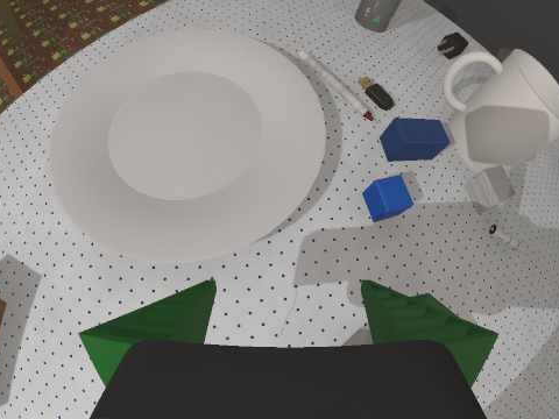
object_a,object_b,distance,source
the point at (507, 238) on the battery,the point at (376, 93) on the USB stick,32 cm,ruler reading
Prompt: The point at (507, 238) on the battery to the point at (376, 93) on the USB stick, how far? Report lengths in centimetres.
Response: 32 cm

